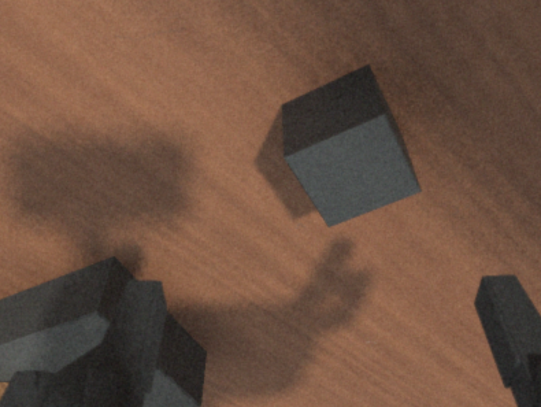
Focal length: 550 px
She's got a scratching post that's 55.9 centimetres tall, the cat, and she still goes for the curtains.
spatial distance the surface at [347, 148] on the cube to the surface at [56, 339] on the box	14.3 centimetres.
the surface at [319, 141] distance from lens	15.9 centimetres.
